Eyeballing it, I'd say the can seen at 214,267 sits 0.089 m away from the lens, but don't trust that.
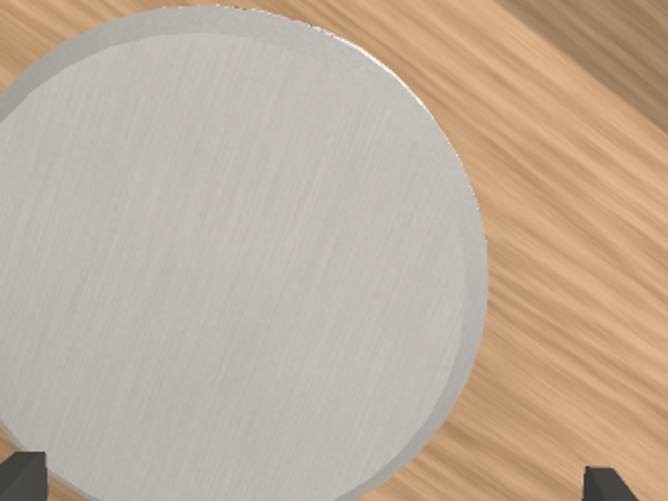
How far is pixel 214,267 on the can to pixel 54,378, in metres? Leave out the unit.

0.031

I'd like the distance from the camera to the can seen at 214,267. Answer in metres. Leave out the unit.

0.111

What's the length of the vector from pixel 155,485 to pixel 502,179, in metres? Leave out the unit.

0.081

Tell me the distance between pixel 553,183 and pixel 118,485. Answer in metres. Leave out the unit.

0.092

